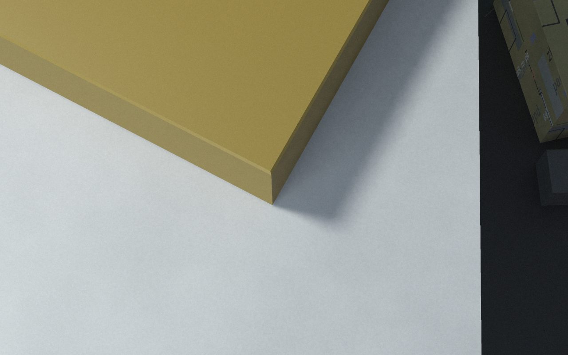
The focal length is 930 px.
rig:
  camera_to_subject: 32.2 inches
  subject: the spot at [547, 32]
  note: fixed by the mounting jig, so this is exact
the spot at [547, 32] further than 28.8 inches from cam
Yep.
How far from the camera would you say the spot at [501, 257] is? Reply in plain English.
Depth: 33.6 inches.
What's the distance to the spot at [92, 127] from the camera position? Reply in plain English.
It's 15.3 inches away.
